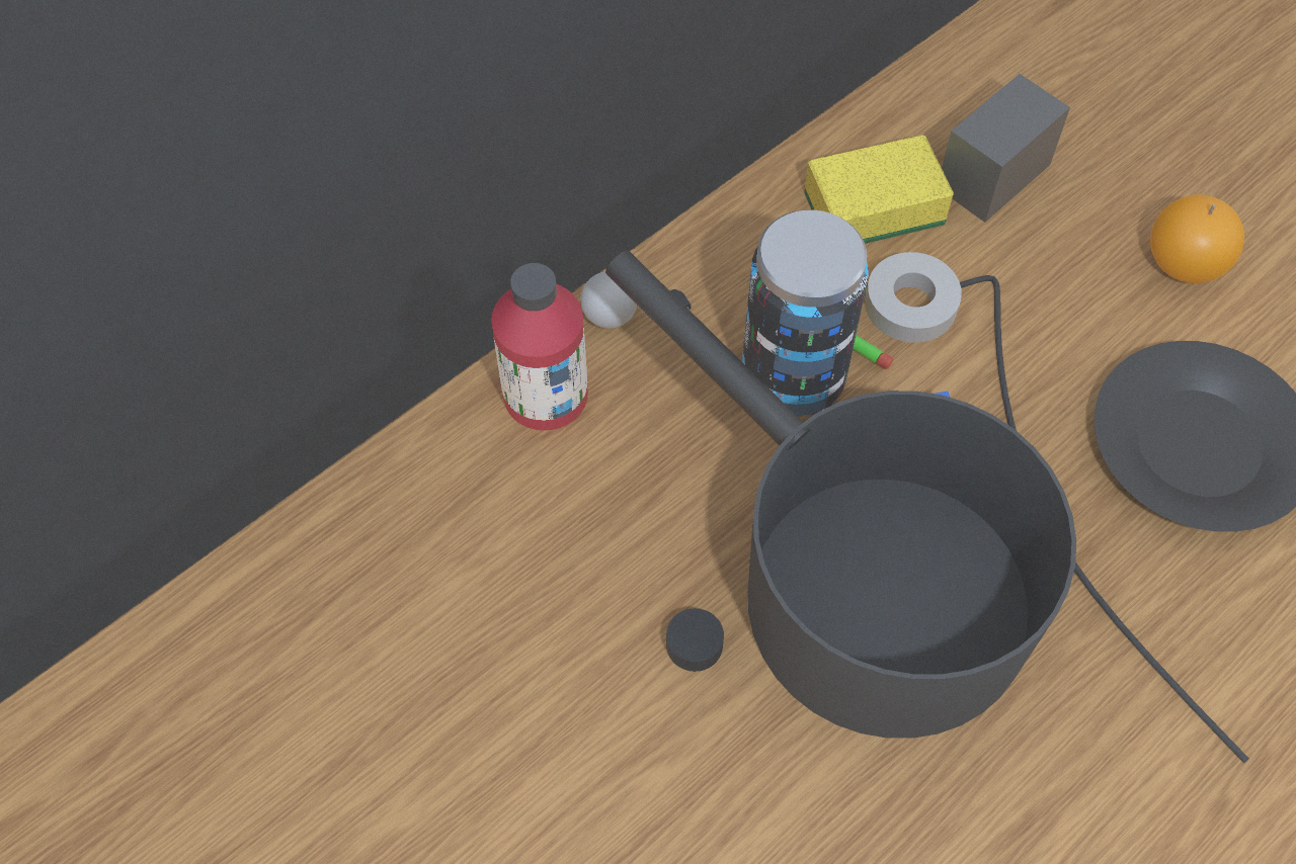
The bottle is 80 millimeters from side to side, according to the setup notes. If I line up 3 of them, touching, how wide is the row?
That comes to 240 millimeters.

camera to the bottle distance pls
1376 millimeters.

